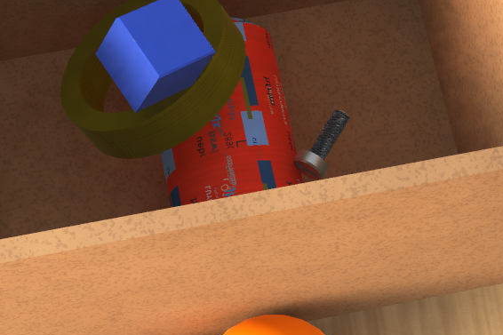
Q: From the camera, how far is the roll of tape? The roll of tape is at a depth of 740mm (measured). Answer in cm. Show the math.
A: Distance ~ 74.0 cm (from the question)
So the depth is 74.0 cm.
